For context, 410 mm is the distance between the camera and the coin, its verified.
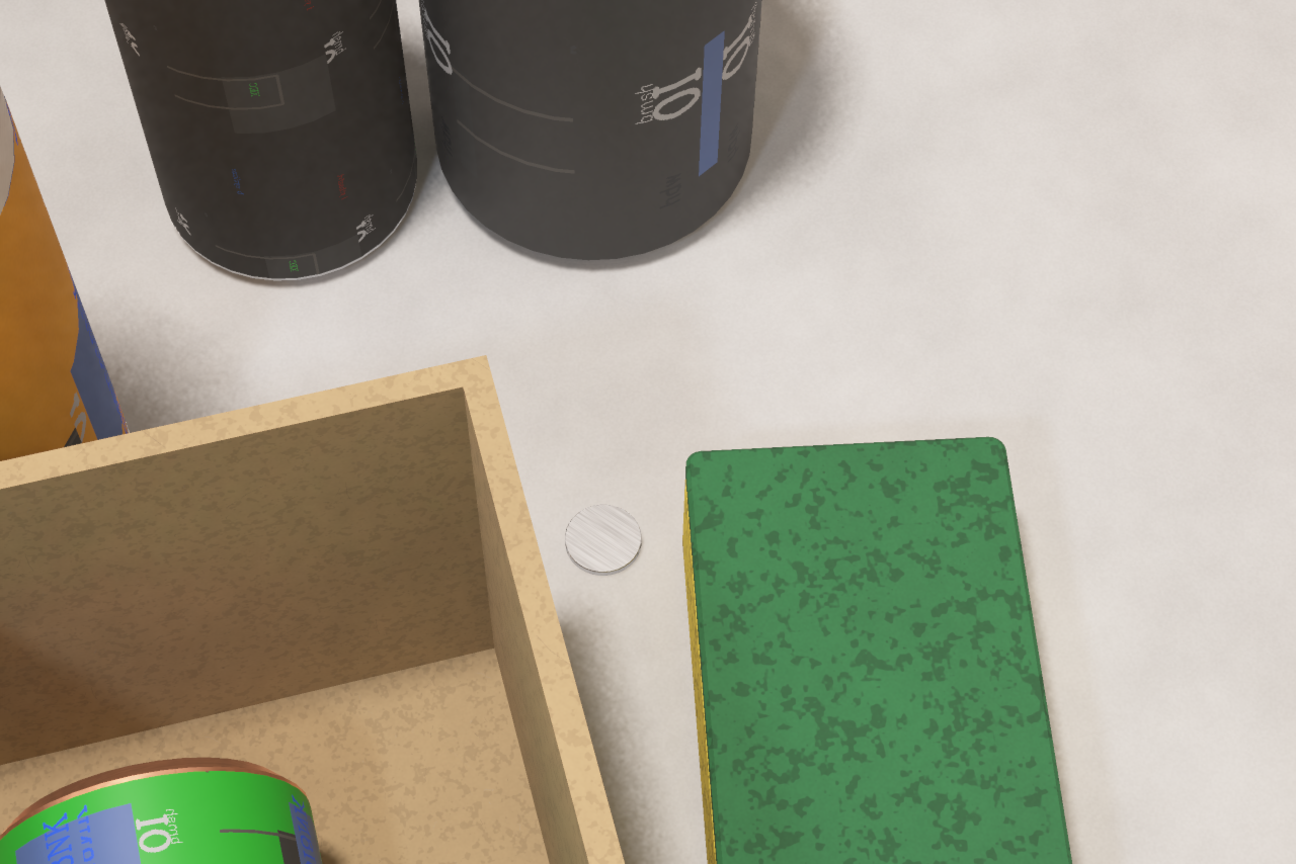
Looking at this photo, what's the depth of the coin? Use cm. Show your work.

Distance = 41.0 cm (as stated)
So the depth is 41.0 cm.
